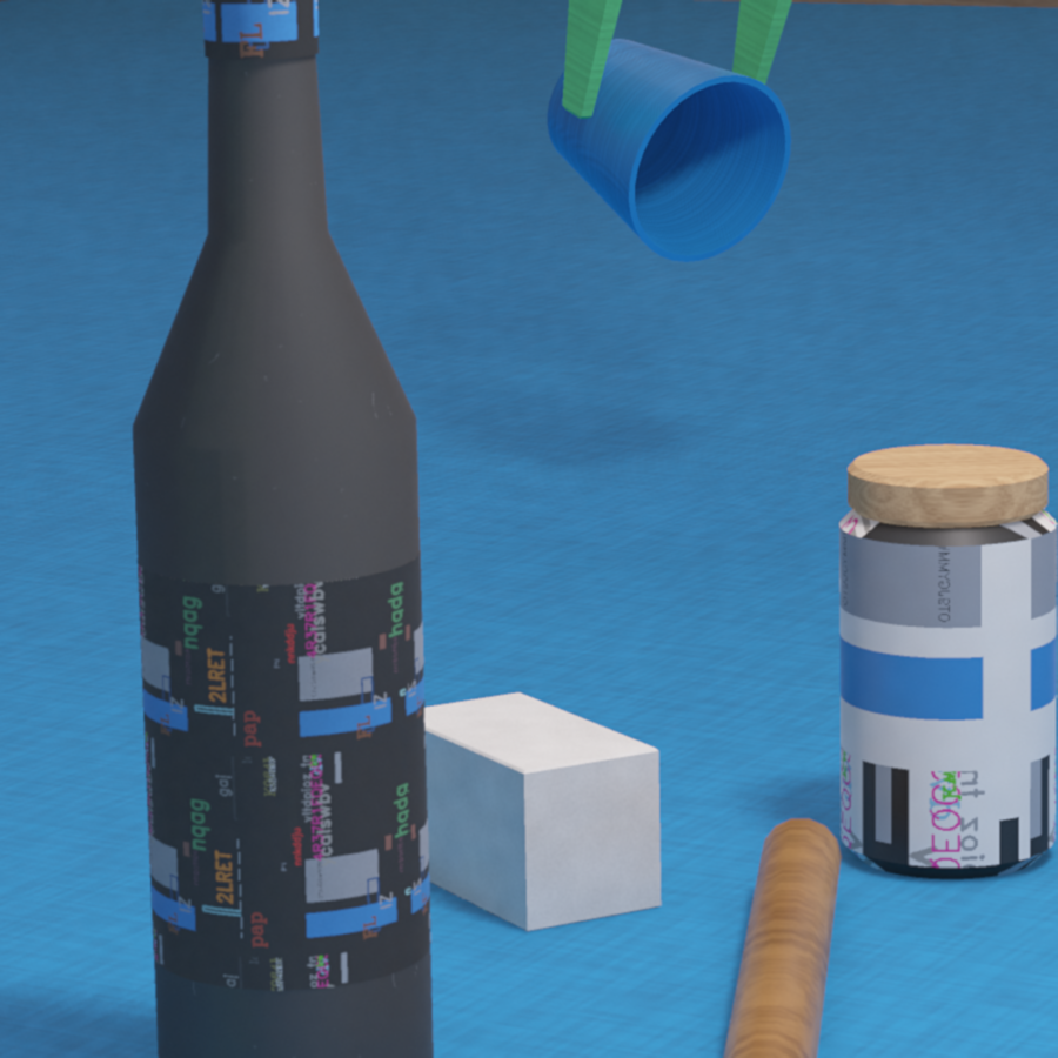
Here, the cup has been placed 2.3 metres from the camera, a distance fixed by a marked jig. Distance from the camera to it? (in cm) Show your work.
Depth = 230.0 cm (from the question)
No estimate is needed, so the answer is 230.0 cm.
